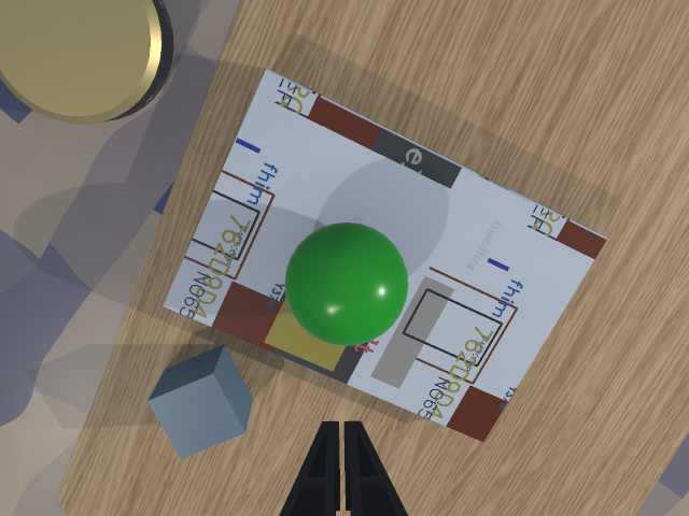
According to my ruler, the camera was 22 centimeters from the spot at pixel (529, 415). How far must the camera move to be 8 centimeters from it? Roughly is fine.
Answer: 14 centimeters.
